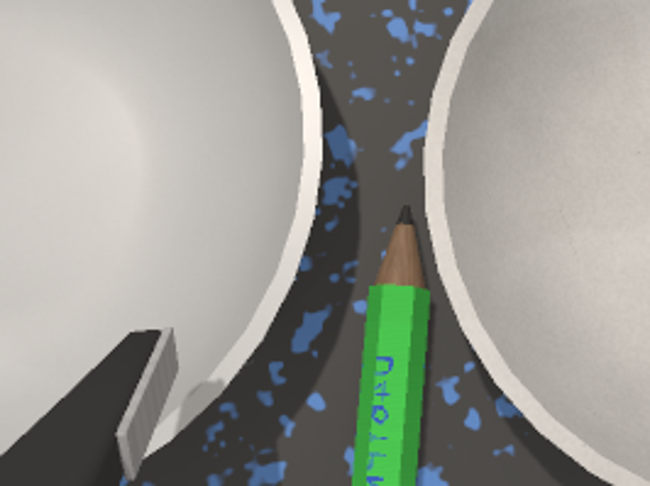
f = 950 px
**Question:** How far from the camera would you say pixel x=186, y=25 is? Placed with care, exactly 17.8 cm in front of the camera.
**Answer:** 17.8 cm.

